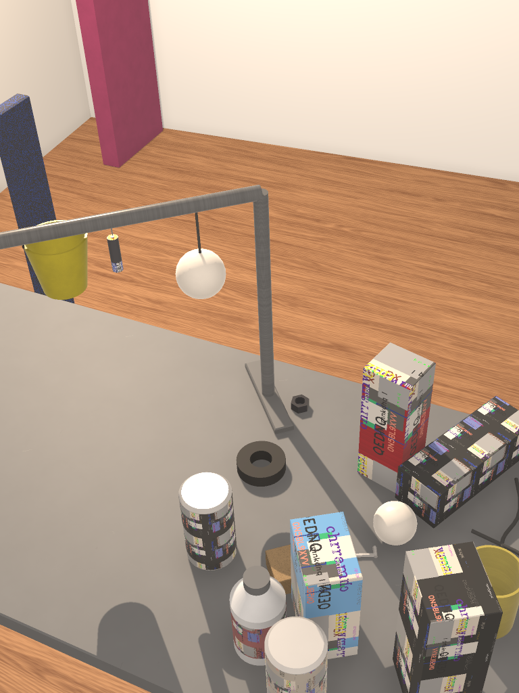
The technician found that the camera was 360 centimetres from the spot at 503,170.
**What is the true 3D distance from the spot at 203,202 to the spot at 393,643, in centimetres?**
59.2 centimetres

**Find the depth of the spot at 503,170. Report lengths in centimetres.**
360 centimetres

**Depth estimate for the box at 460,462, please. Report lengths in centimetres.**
115.8 centimetres

